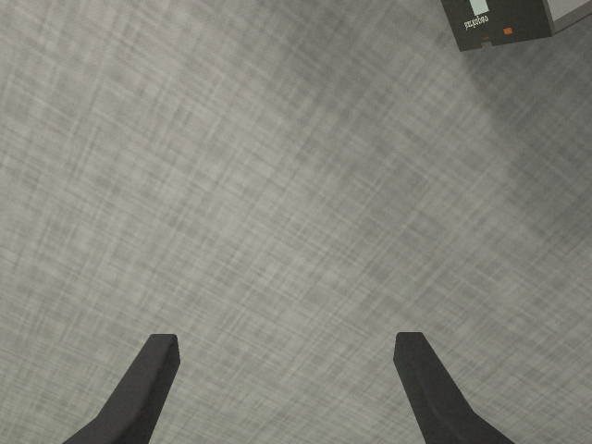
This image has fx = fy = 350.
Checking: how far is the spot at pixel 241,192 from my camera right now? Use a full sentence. The spot at pixel 241,192 has a depth from the camera of 8.1 in.
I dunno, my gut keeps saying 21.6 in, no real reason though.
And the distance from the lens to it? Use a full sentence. The depth of the spot at pixel 241,192 is 8.1 in.
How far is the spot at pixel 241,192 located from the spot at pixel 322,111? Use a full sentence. Taking depth into account, the spot at pixel 241,192 and the spot at pixel 322,111 are 2.5 in apart.
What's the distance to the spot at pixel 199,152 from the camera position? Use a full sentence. Relative to the camera, the spot at pixel 199,152 sits at a depth of 7.8 in.
